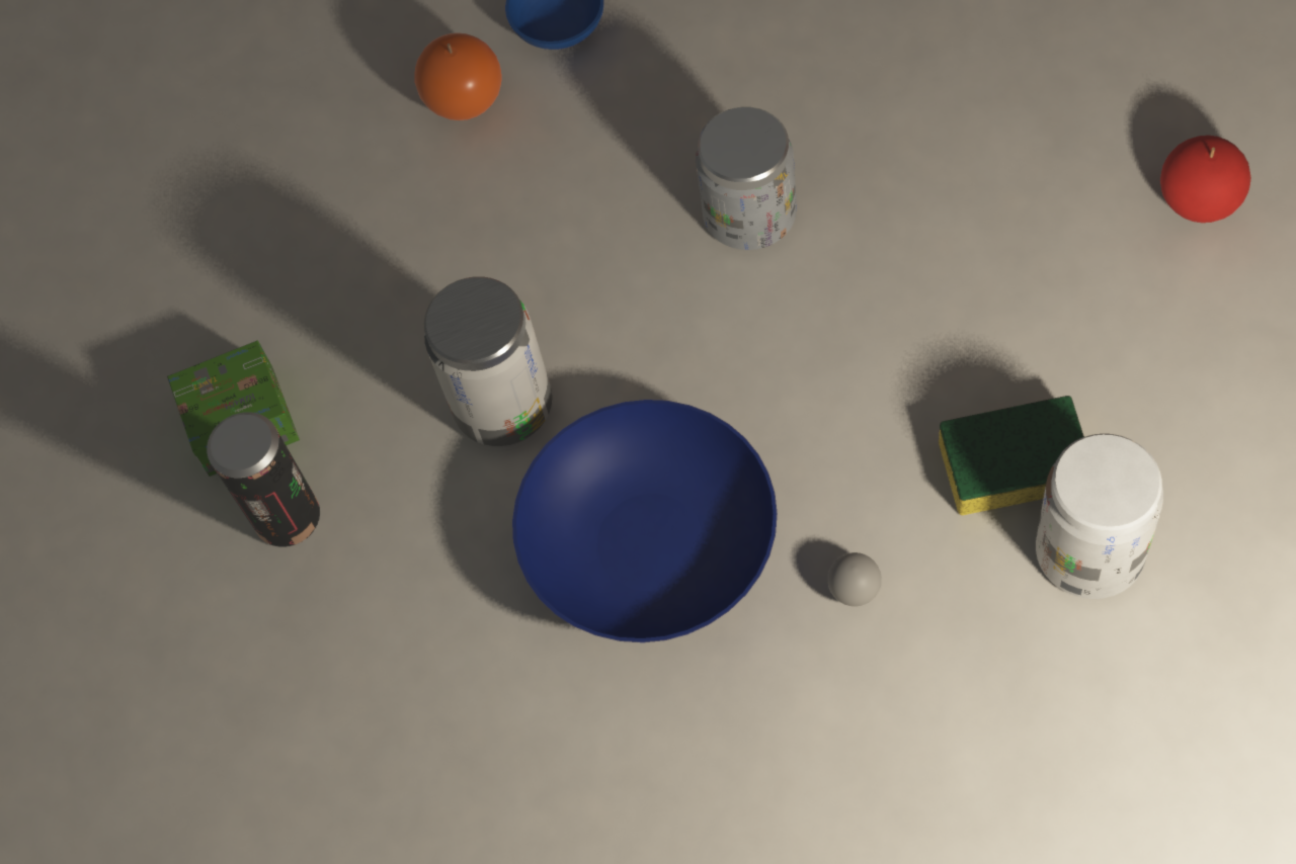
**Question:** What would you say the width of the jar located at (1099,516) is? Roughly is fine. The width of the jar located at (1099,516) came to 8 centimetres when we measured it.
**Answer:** Using the given value, 8 centimetres.

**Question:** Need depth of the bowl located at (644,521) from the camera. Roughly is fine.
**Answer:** The camera is 160 centimetres from the bowl located at (644,521).

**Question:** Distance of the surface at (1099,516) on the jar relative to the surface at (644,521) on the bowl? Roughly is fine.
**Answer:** It comes to 36 centimetres.

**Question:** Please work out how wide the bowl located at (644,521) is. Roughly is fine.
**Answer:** 20 centimetres wide.

